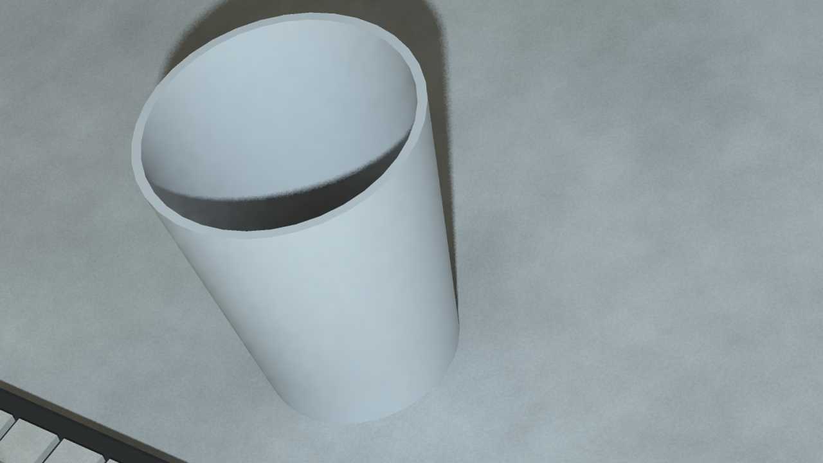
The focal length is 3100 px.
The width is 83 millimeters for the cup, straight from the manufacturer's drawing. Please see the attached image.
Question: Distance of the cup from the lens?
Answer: Approximately 978 millimeters

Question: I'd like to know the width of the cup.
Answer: 83 millimeters

